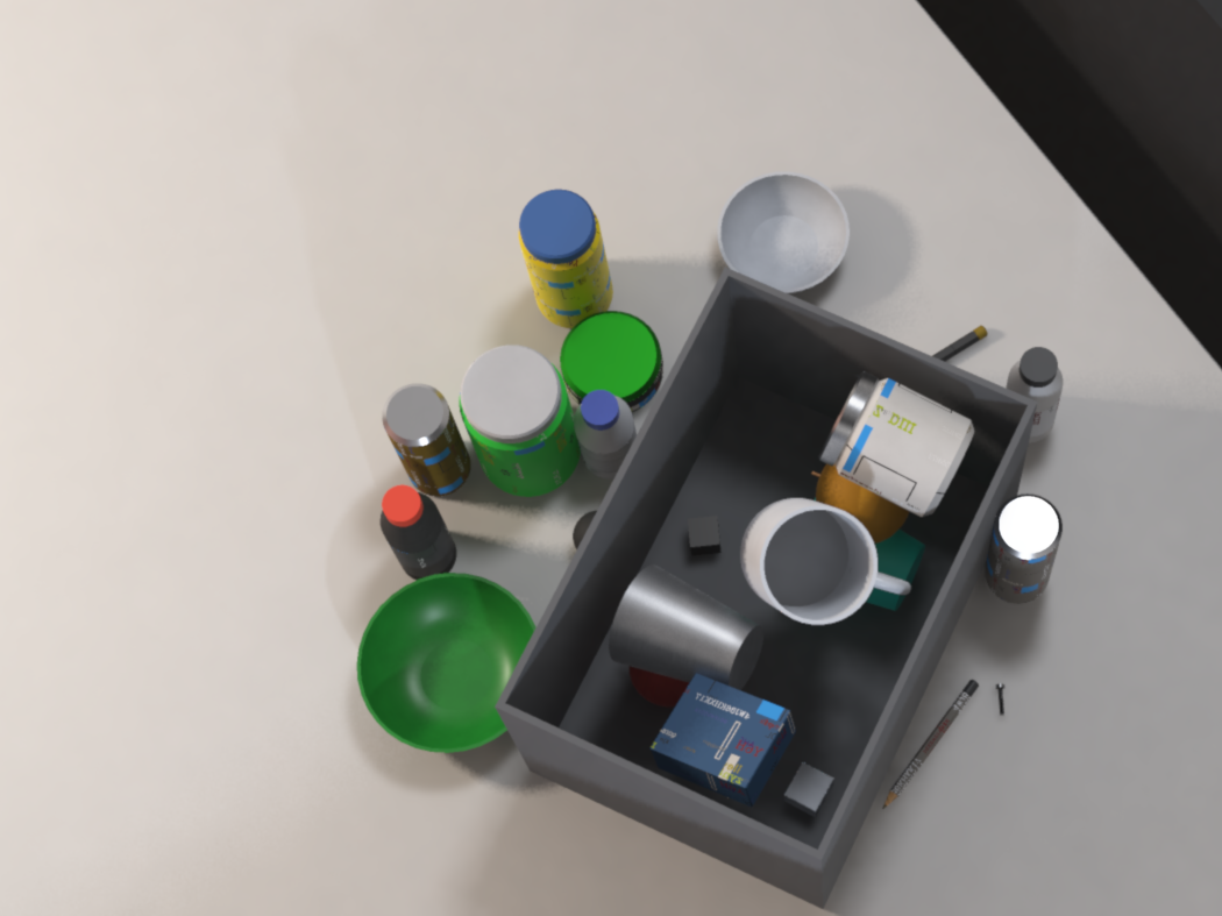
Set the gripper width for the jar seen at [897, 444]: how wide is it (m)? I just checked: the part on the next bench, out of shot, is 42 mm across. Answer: 0.1
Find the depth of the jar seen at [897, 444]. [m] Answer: 1.87
